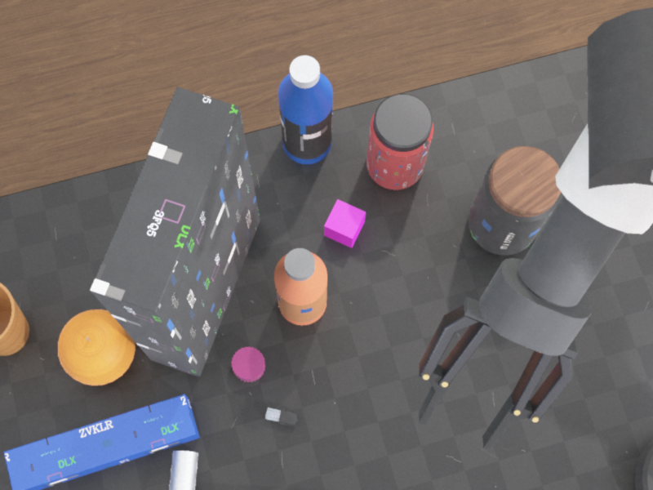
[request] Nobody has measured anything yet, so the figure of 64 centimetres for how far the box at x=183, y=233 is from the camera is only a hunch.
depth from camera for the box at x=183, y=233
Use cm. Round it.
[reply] It's about 83 centimetres away.
